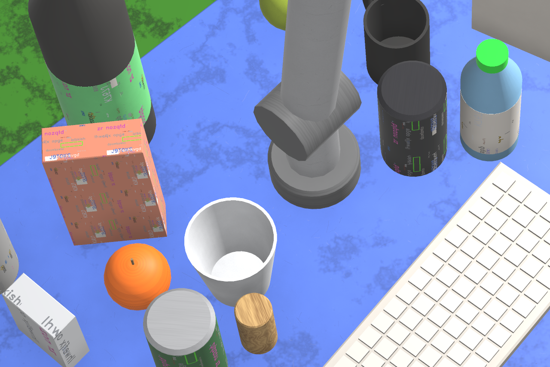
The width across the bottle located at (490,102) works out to 0.06 metres.
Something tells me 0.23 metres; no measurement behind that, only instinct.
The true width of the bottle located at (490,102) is 0.06 metres.
